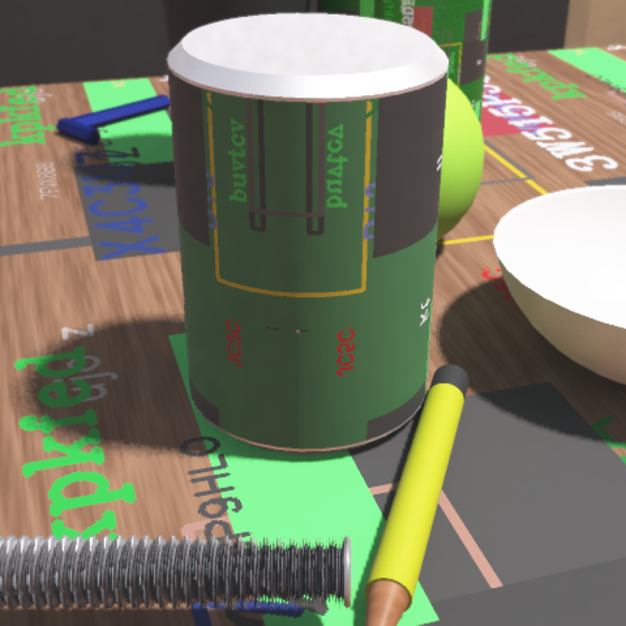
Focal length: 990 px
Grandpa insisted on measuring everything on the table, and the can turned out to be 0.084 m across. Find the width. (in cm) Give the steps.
True span: about 8.4 cm (your figure)
Answer: 8.4 cm
